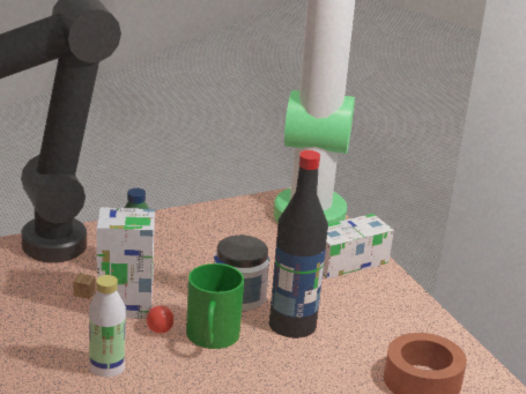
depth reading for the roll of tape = 1.7 m
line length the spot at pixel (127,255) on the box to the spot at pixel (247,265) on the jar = 0.19 m
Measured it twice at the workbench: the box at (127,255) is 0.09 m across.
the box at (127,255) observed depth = 1.92 m
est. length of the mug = 0.14 m
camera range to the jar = 1.96 m
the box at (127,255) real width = 0.09 m
